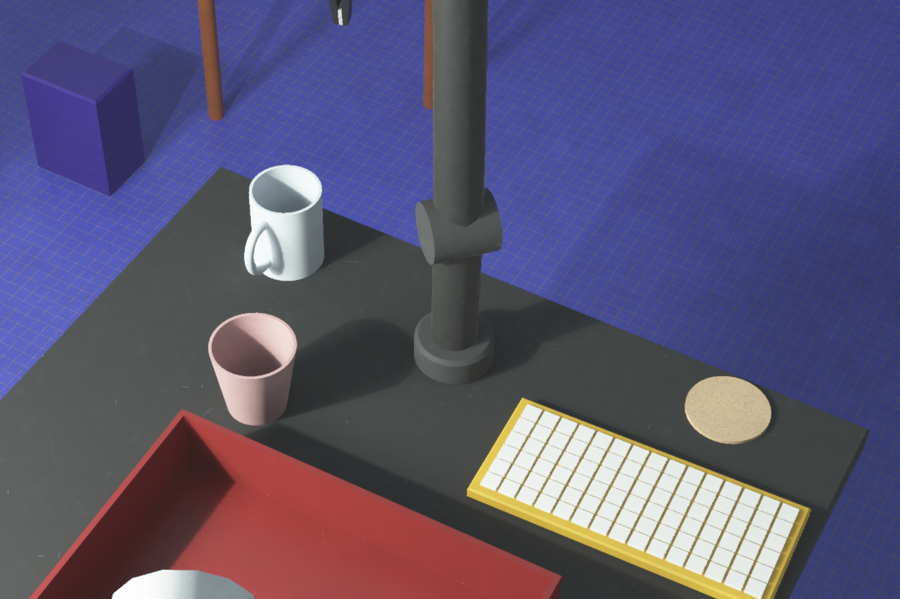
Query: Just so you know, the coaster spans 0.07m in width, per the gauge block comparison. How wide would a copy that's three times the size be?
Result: 0.21m
